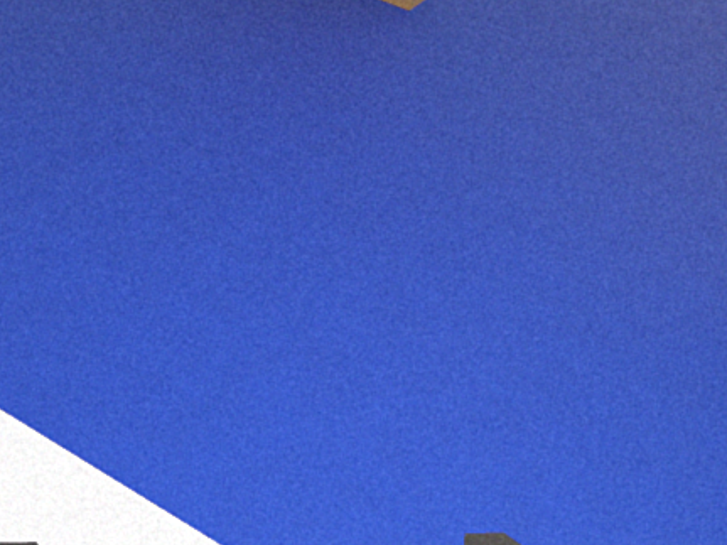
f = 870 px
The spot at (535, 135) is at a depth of 226 cm.
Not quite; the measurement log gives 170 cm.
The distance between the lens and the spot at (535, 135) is 170 cm.
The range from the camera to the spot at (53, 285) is 110 cm.
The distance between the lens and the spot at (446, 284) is 128 cm.
